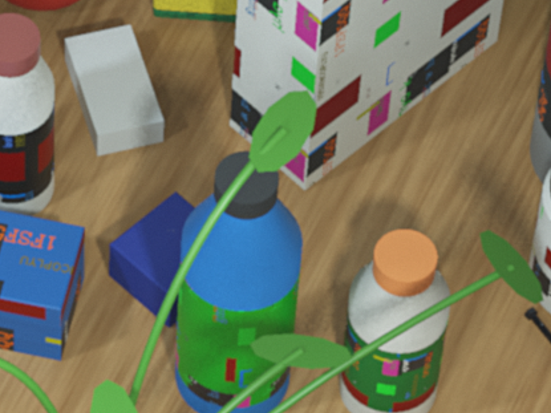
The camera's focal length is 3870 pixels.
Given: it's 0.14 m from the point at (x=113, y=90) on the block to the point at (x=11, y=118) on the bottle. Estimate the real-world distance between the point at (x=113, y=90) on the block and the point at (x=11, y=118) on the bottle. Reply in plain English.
The vector from the point at (x=113, y=90) on the block to the point at (x=11, y=118) on the bottle has a length of 0.14 m.
